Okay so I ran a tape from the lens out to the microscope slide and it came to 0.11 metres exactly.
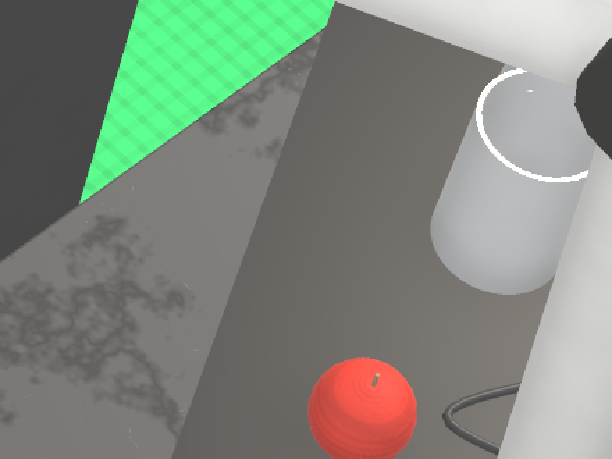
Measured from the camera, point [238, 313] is 2.53 metres away.
